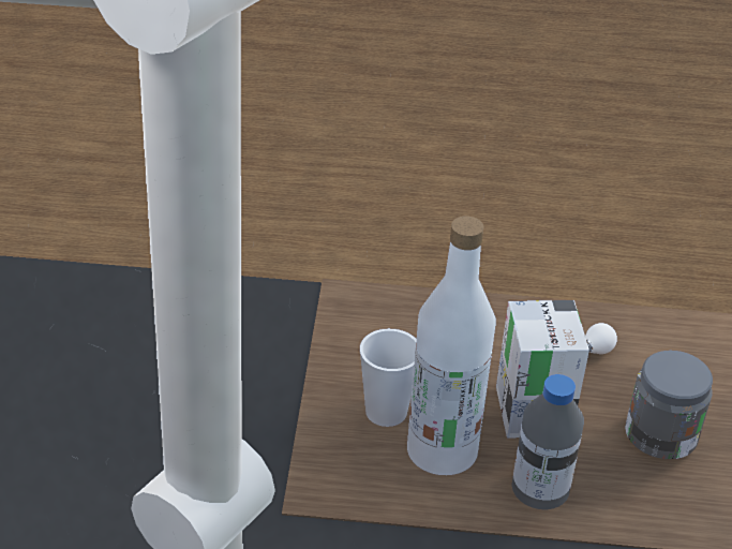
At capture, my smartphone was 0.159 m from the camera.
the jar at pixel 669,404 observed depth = 1.365 m
